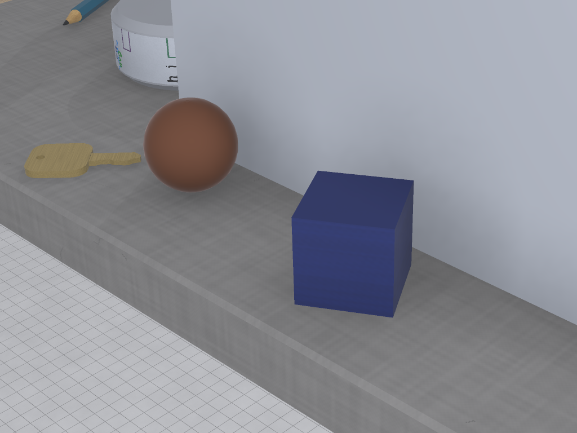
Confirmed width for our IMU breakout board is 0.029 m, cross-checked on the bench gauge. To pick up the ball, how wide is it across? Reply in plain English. 0.039 m or so.
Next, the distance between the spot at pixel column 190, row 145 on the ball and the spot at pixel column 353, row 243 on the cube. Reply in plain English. The distance is about 0.1 m.
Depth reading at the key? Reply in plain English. Maybe 0.481 m.
